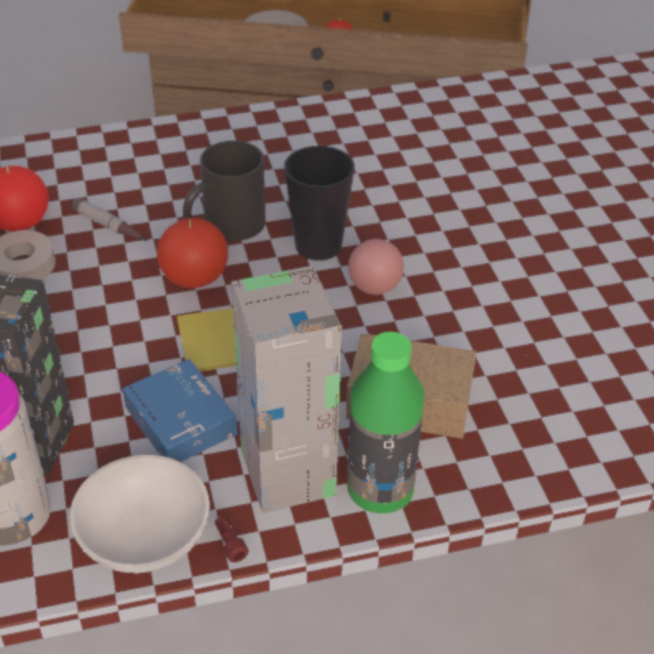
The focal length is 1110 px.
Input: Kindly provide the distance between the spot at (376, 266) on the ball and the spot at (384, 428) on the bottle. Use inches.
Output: 10.8 inches
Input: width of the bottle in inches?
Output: 2.2 inches
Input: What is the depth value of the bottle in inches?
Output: 34.3 inches
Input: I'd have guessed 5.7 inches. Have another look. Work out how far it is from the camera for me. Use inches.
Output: 34.3 inches
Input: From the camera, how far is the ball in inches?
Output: 43.6 inches
